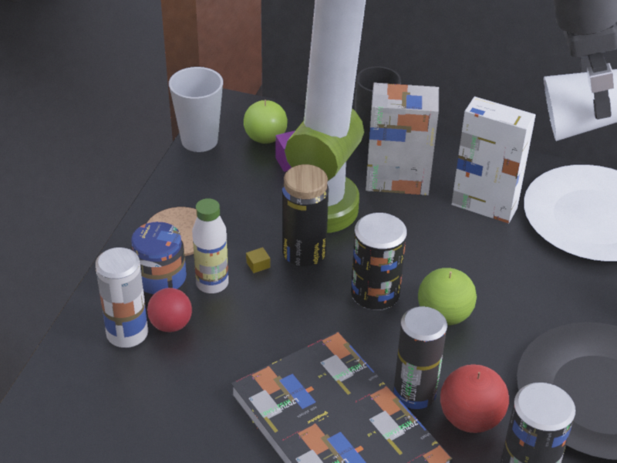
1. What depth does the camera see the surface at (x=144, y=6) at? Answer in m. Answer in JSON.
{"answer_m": 3.61}
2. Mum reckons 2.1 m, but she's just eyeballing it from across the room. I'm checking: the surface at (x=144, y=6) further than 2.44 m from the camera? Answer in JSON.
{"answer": true}
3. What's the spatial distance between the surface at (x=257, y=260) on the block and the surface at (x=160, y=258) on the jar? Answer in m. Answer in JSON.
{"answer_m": 0.16}
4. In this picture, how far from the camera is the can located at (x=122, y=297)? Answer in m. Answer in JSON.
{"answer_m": 1.35}
